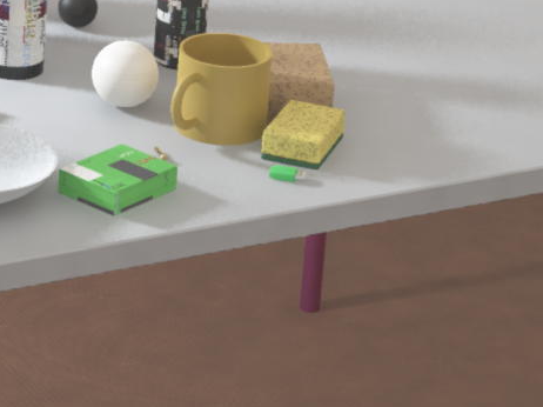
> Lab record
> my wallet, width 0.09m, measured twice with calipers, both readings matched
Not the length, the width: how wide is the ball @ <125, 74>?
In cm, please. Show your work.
Distance from the camera ≈ 303.5 cm
Endpoints: (93, 74), (158, 74)
Span in pixels = 158 - 93 = 65 px
Focal length ≈ 3040 px
Physical span = distance from the camera * span in pixels / focal length = 303.5 * 65 / 3040 = 6.5 cm
